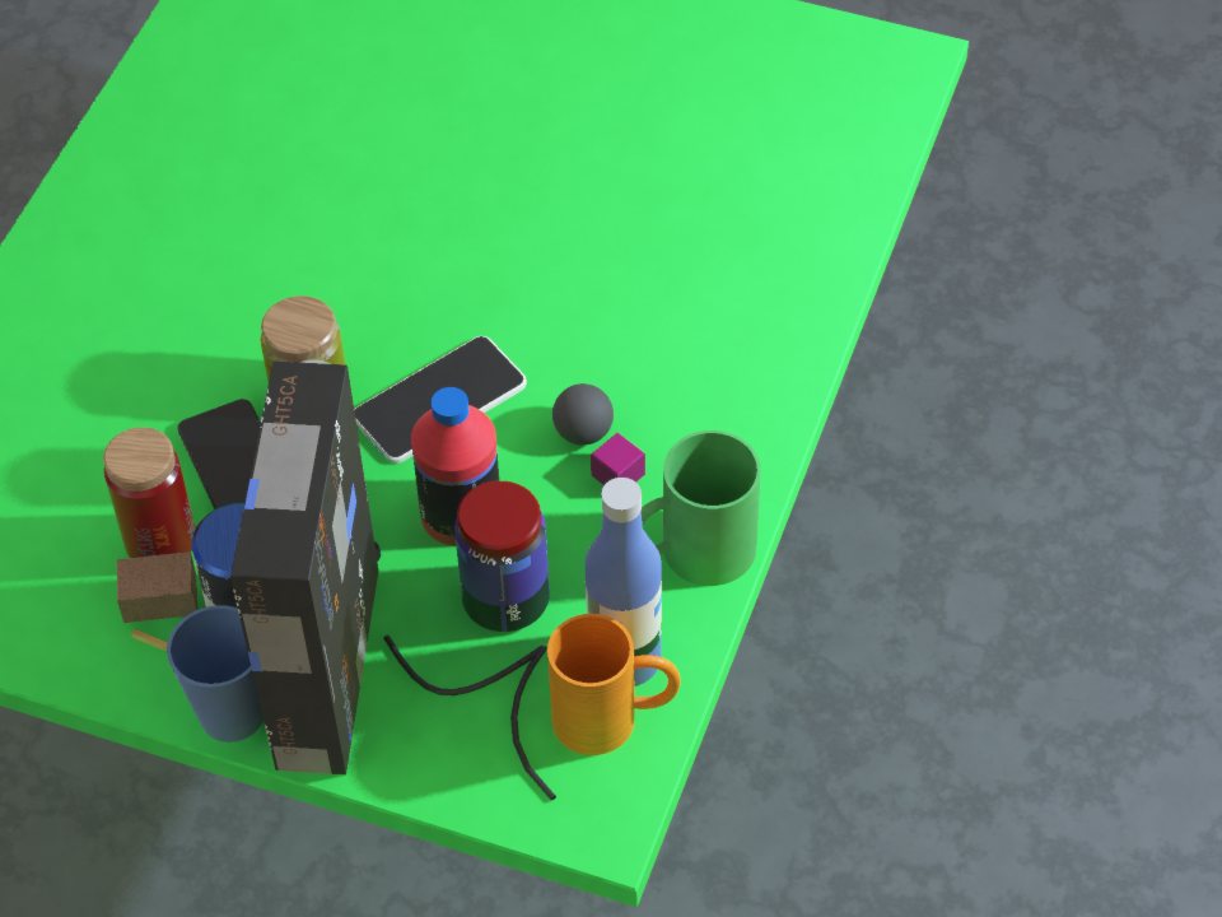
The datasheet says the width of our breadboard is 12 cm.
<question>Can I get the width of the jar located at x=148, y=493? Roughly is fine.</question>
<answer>6 cm</answer>
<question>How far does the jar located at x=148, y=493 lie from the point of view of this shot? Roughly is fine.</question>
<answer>215 cm</answer>
